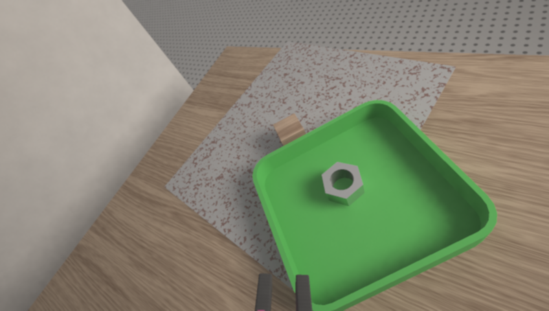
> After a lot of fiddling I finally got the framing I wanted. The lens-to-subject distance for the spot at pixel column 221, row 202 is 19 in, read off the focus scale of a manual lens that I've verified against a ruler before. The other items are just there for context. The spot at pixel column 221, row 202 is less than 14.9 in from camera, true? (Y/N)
N
